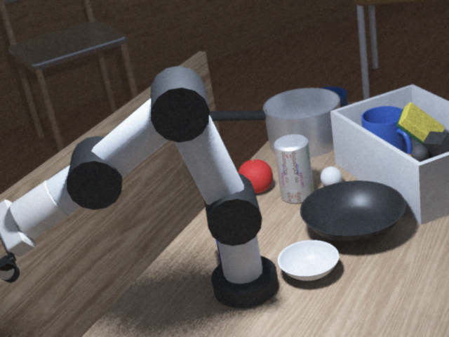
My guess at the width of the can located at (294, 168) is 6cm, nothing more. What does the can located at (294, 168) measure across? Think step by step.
Depth: about 141.9 cm
Edges: (278, 171), (310, 166)
Apparent size = sqrt((310 - 278)^2 + (171 - 166)^2) = 32 px
Focal length: about 740 px
True size = depth * apparent size / focal length = 141.9 * 32 / 740 = 6.1 cm
